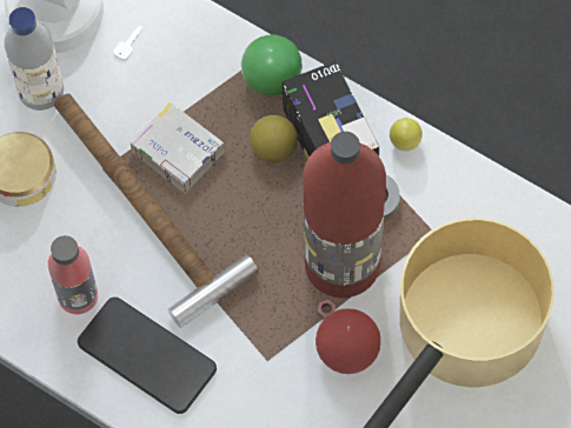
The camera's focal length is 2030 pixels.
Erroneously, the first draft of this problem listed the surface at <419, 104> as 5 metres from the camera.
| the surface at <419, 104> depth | 3.4 metres |
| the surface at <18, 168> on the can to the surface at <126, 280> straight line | 0.2 metres |
